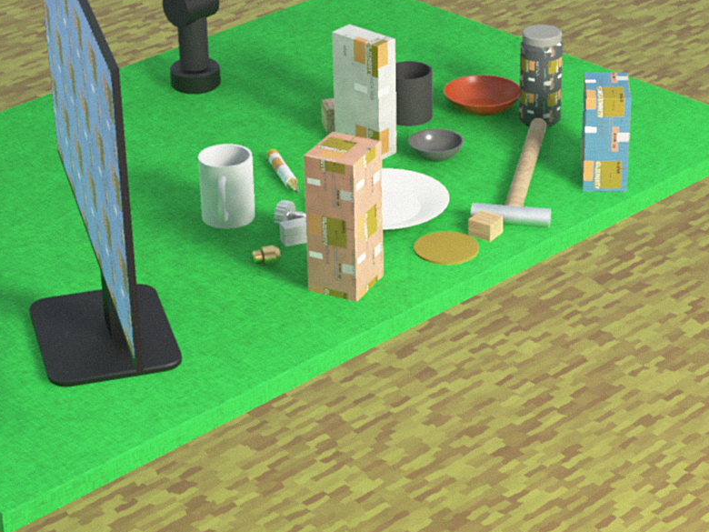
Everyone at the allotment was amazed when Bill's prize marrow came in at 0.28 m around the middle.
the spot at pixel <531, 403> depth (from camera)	4.21 m
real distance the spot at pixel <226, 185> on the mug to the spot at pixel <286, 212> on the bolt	0.09 m
